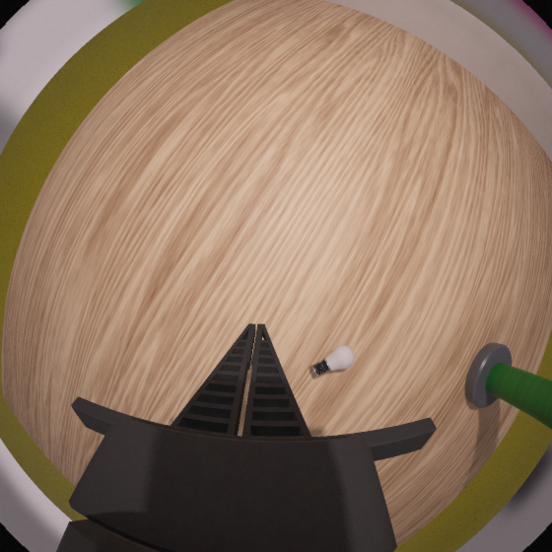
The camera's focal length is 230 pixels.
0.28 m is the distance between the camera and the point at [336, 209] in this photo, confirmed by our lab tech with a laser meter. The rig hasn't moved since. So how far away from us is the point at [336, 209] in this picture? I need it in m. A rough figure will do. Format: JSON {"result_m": 0.28}
